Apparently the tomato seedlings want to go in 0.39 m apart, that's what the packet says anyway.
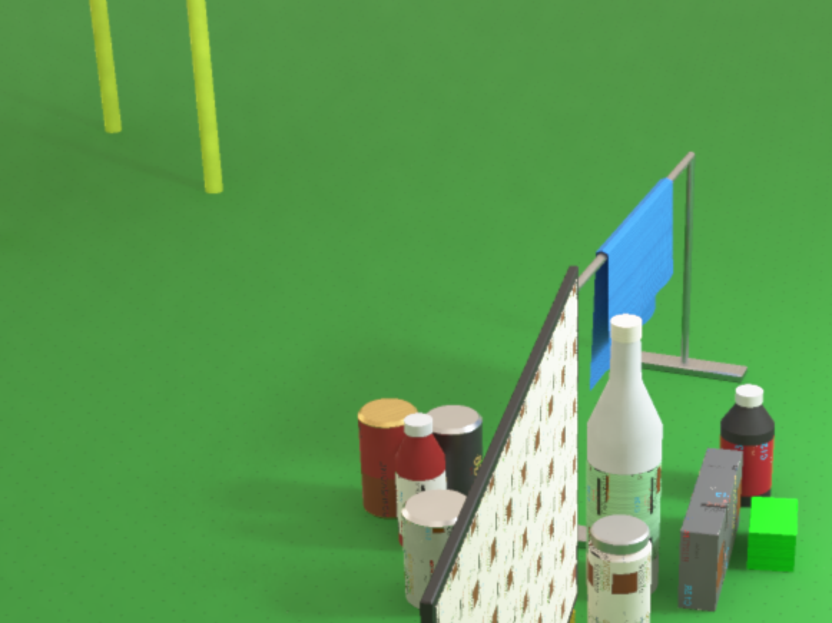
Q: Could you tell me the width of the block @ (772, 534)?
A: roughly 0.05 m
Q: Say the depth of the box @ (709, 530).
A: roughly 1.89 m
